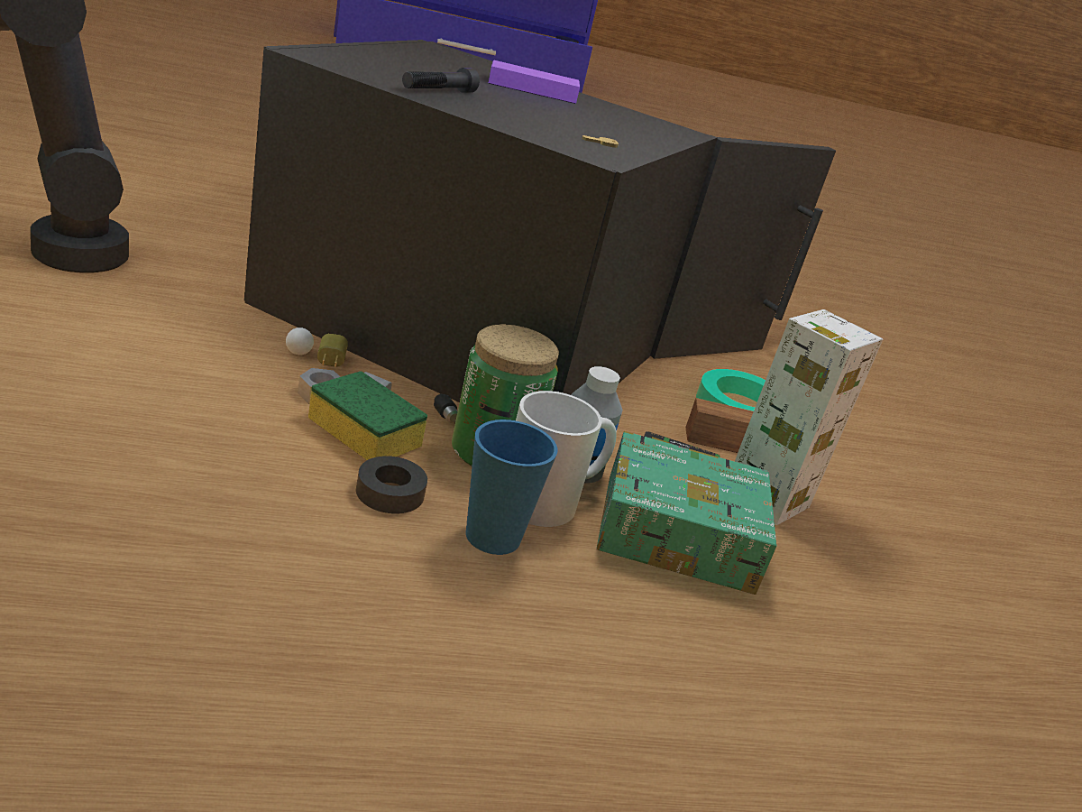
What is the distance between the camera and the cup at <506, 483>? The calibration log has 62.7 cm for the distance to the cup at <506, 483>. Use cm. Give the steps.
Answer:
Depth ≈ 62.7 cm (your figure)
So the depth is 62.7 cm.
